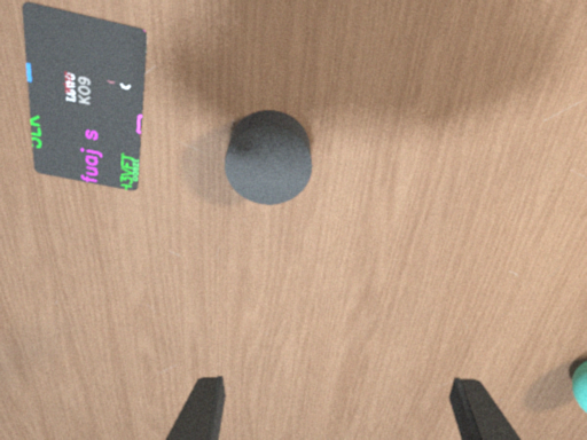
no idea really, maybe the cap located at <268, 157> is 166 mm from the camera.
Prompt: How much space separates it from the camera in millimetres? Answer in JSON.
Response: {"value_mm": 222}

